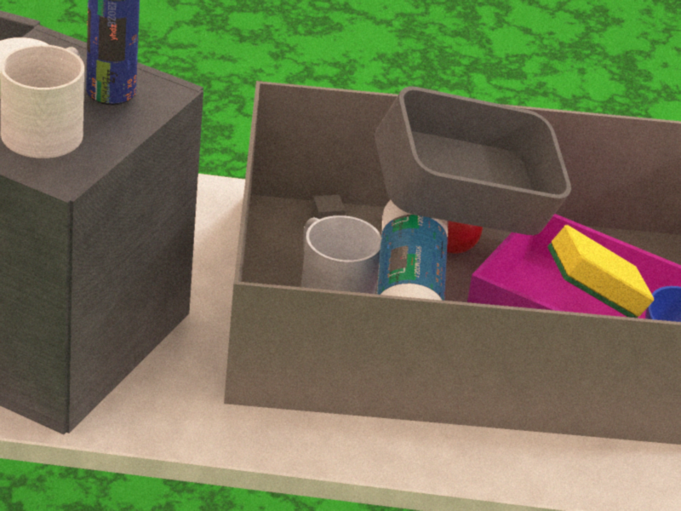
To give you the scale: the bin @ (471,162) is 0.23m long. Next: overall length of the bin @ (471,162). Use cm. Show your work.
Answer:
True size = 23.0 cm, as given
Answer: 23.0 cm
